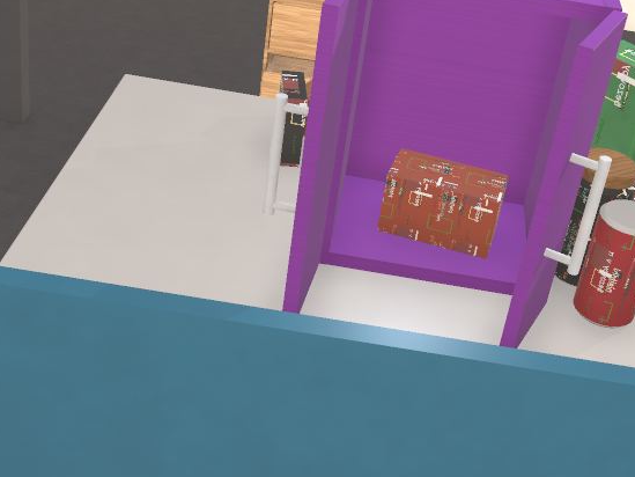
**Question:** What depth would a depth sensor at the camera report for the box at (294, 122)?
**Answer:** Approx. 128.3 centimeters

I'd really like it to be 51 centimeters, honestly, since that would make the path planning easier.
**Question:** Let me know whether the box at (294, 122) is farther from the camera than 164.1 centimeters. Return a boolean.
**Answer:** False

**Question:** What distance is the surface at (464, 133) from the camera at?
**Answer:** Approx. 123.5 centimeters

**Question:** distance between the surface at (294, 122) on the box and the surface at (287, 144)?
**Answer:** Approx. 3.1 centimeters

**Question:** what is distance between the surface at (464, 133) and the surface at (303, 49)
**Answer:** Approx. 135.6 centimeters

